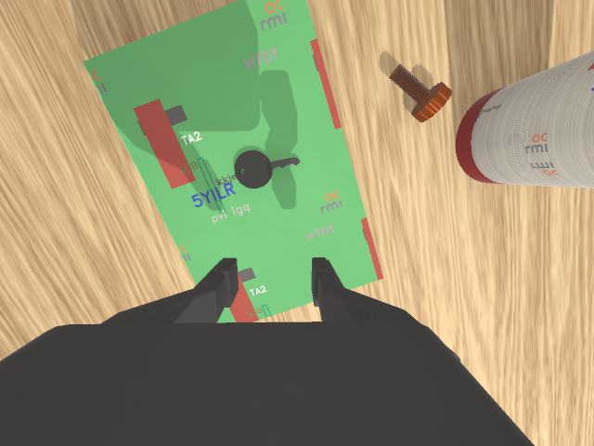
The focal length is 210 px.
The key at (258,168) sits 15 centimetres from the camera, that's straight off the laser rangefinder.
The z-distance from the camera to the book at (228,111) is 14.5 centimetres.
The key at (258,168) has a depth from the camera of 15 centimetres.
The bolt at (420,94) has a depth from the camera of 14.4 centimetres.
